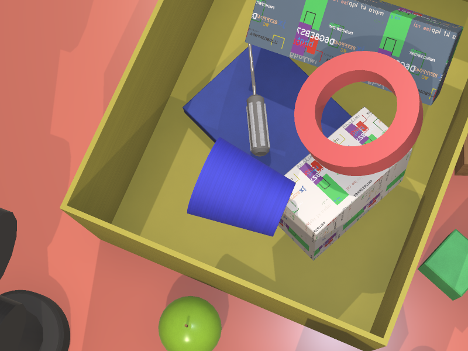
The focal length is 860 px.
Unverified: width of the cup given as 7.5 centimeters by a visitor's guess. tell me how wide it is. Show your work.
Depth ≈ 73.1 cm
Endpoints: (200, 173), (284, 209)
Size in the image = √((284 - 200)² + (209 - 173)²) = 91 px
Physical size = depth × size in the image / focal length = 73.1 × 91 / 860 = 7.7 cm
